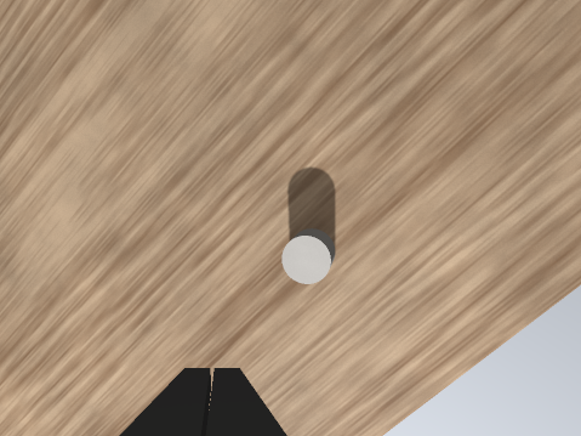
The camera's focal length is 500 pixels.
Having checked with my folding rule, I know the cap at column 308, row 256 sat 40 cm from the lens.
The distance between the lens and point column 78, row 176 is 47 cm.
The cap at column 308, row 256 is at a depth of 40 cm.
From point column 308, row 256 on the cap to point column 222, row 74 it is 17 cm.
